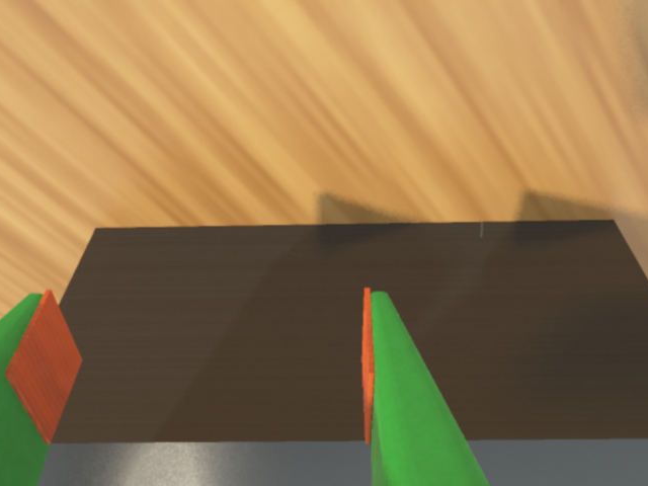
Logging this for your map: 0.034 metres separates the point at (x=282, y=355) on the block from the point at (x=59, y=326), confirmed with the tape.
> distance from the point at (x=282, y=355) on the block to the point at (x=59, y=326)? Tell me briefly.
0.034 metres
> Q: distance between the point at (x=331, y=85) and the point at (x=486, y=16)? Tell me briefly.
Straight line: 0.025 metres.
